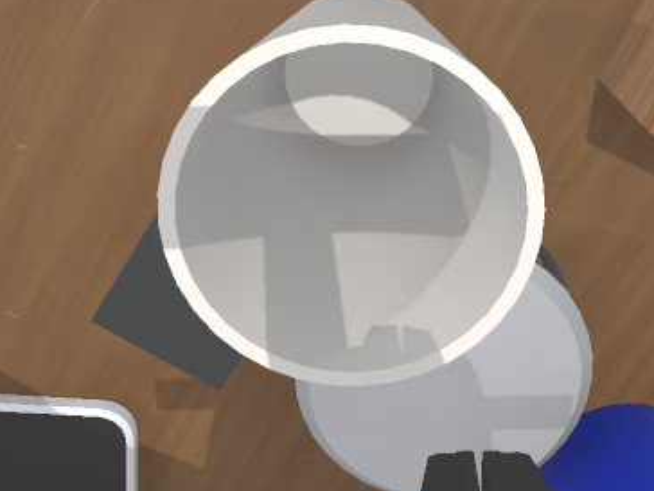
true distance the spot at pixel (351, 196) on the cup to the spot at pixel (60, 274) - 10.5 centimetres
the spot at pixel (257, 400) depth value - 32.3 centimetres
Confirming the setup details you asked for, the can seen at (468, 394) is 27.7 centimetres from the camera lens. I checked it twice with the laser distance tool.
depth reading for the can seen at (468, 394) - 27.7 centimetres
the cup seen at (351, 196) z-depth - 25.2 centimetres
